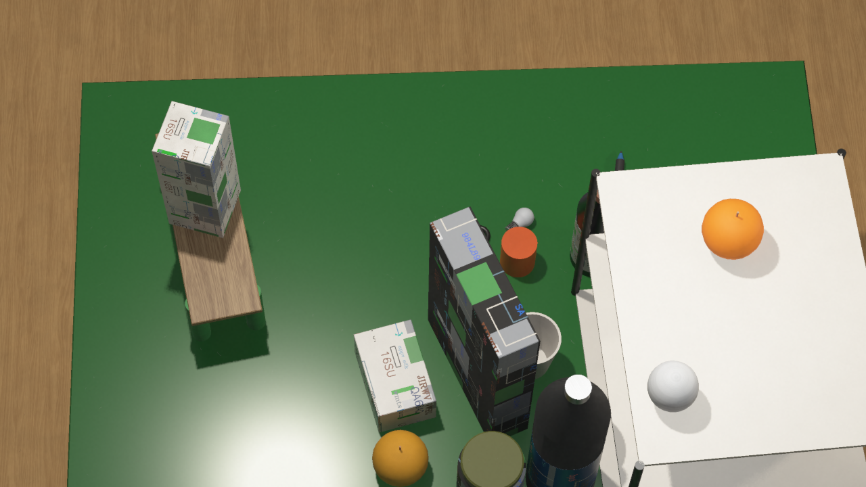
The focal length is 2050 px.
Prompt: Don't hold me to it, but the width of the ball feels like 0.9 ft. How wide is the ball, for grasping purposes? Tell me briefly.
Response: The physical width of the ball comes out to 0.2 ft.

